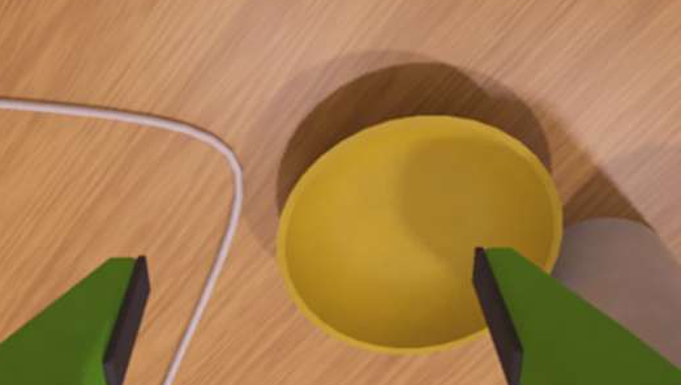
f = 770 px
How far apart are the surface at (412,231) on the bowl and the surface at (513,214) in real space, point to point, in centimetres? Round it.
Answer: About 4 centimeters.
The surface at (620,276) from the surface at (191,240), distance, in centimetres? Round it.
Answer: The distance is about 16 centimeters.
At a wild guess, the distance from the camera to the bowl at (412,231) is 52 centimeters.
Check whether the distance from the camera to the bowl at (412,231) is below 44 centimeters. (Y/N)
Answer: Y.
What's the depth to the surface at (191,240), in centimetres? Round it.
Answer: It's about 29 centimeters away.
